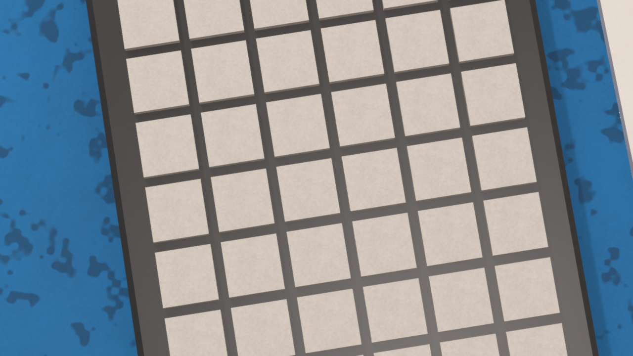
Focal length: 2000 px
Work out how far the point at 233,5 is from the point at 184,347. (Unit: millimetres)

100mm.

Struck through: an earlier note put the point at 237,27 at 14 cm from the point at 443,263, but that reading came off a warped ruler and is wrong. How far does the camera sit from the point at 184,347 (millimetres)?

565mm.

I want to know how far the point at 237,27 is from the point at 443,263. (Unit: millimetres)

91mm.

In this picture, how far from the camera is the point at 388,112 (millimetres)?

574mm.

